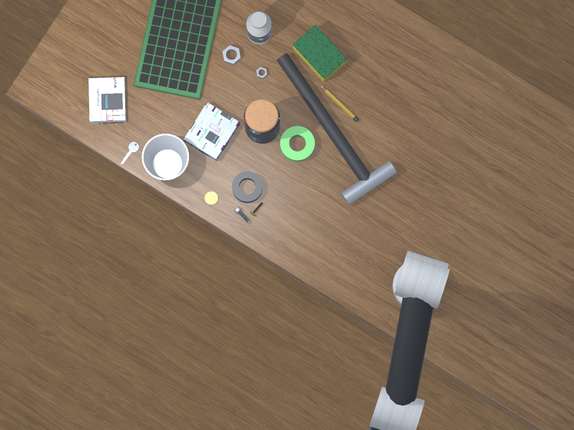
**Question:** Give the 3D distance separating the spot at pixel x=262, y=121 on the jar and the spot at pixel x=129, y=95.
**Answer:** That's roughly 0.29 m.

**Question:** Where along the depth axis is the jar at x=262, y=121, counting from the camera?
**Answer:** It's 4.66 m away.

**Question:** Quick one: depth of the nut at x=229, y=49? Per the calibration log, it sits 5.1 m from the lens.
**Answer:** Using the given value, 5.1 m.

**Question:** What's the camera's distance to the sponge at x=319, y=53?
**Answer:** Depth: 5.07 m.

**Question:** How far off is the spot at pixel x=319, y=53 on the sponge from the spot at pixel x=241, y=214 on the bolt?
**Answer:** Straight line: 0.36 m.

